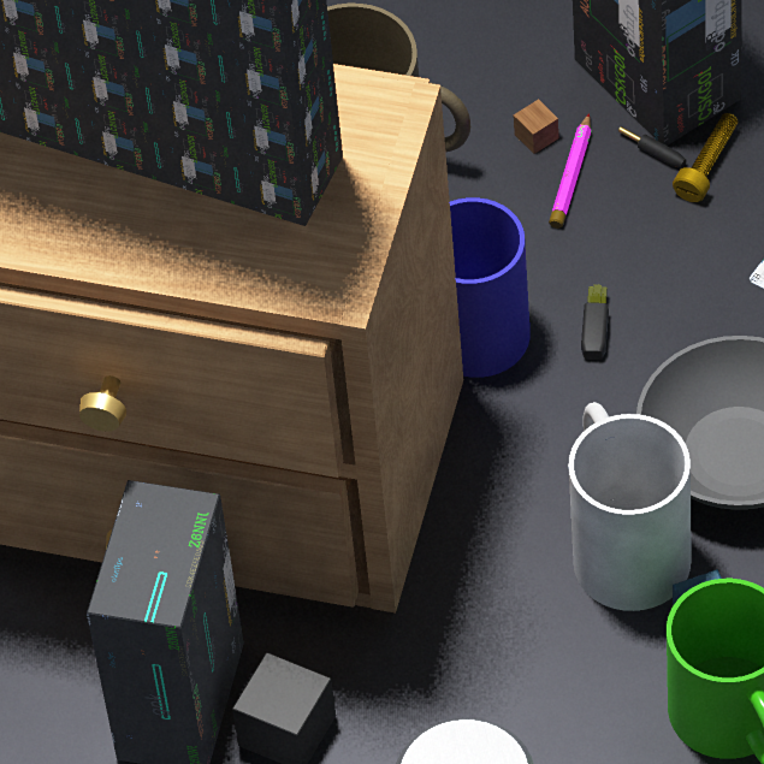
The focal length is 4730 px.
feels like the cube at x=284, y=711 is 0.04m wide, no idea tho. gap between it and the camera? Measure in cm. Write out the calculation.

Physical span: about 5.9 cm
Endpoints: (241, 694), (327, 729)
Apparent span = sqrt((327 - 241)^2 + (729 - 694)^2) = 93 px
Distance = focal length * physical span / apparent span = 4730 * 5.9 / 93 = 300.1 cm
